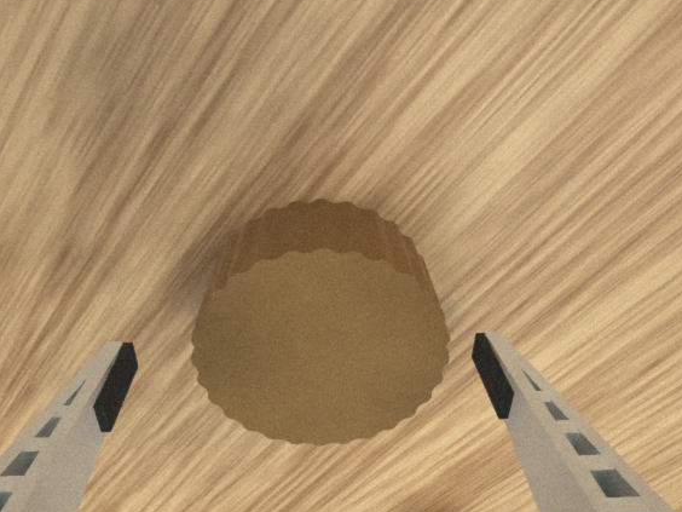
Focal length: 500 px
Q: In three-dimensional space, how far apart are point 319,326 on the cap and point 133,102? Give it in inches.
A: 2.6 in.
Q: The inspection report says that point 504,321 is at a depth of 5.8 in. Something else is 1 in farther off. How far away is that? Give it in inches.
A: 6.8 in.
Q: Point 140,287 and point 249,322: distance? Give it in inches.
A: 1.6 in.
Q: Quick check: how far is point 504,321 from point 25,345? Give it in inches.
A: 5.5 in.
